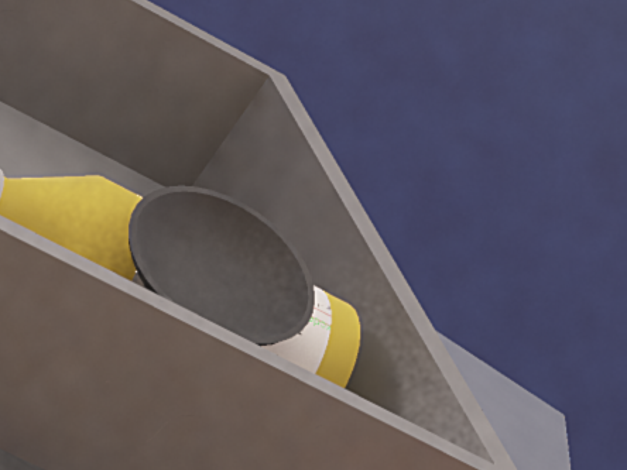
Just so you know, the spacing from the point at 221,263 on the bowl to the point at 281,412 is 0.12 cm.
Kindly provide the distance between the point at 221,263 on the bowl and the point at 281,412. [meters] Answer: About 0.12 m, going by the photo. Is 0.12 cm a typo?
